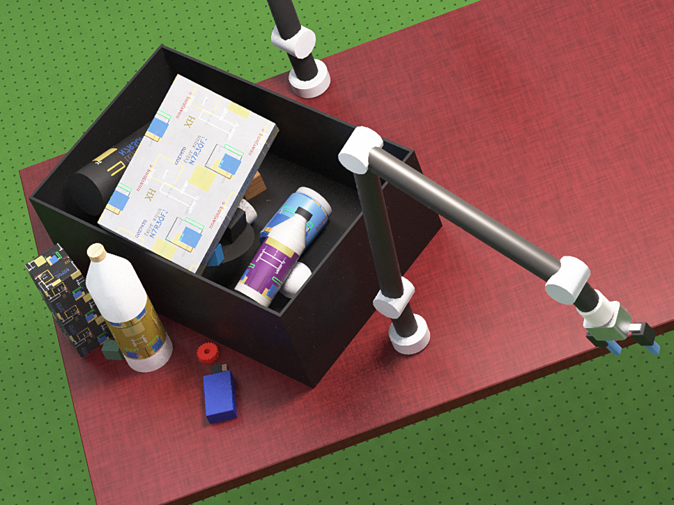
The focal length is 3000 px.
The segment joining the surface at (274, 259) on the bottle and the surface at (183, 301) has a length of 0.2 m.
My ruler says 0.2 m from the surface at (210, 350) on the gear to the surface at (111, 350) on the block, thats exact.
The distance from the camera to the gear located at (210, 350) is 5.9 m.
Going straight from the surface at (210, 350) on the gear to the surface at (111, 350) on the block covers 0.2 m.
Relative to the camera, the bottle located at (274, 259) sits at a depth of 5.8 m.
